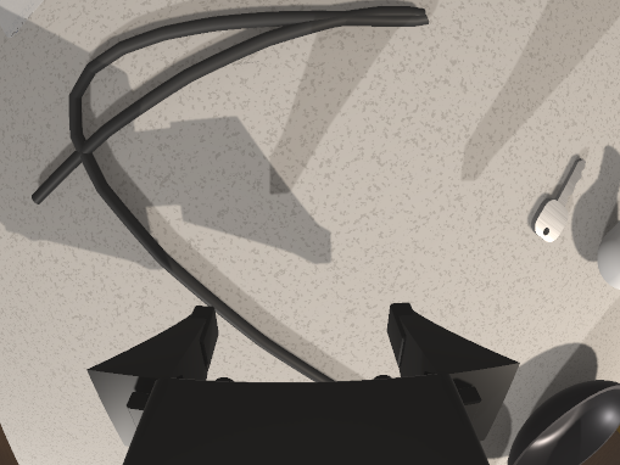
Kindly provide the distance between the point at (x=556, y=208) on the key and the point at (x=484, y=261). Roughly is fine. approximately 4 cm
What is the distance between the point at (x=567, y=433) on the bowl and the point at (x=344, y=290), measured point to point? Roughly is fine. approximately 24 cm
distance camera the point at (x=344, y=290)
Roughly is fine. approximately 16 cm
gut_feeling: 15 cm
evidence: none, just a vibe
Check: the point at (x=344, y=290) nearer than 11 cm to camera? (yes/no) no
